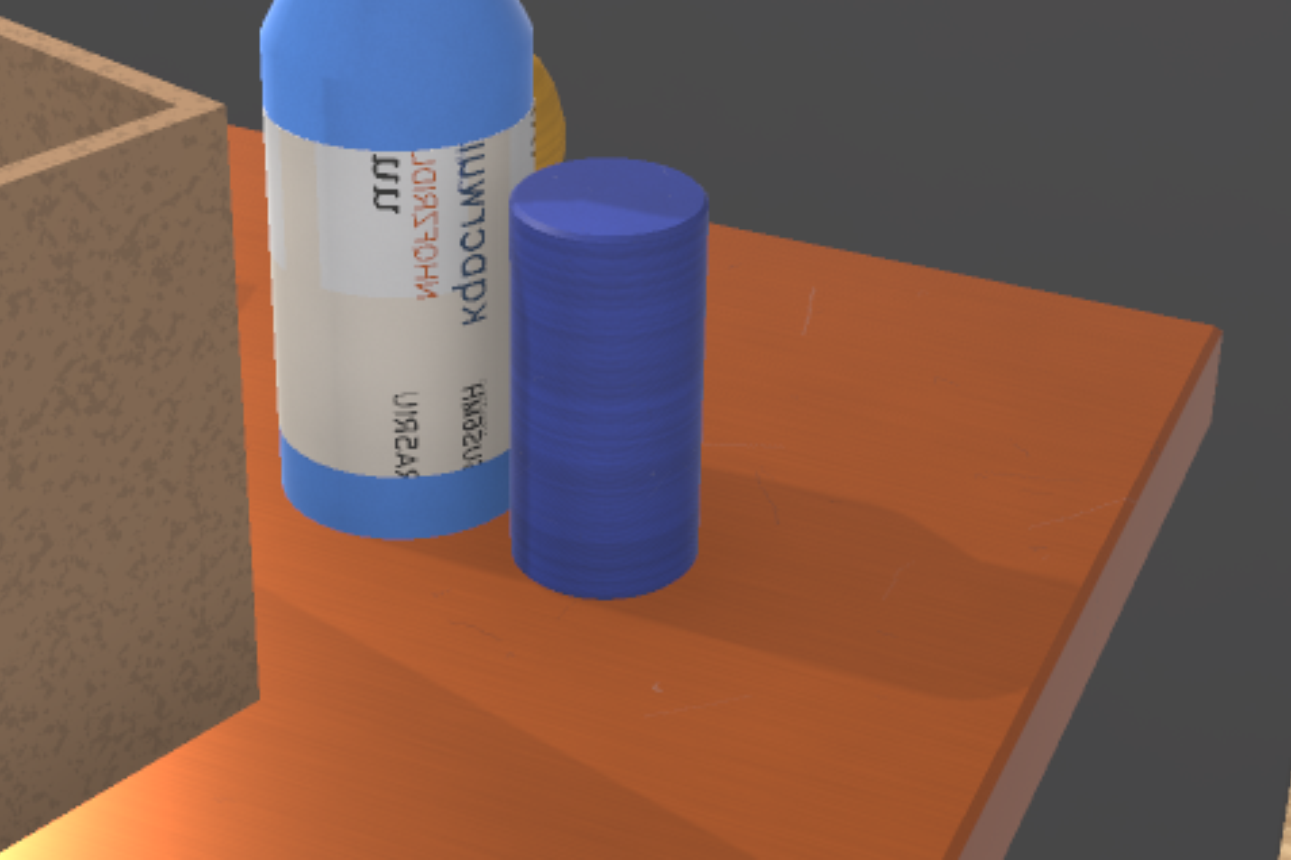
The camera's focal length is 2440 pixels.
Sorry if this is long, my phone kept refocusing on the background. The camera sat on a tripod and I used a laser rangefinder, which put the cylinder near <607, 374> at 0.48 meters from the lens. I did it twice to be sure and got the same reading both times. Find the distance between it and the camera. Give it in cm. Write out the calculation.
Depth ≈ 48.0 cm, as given
So the depth is 48.0 cm.
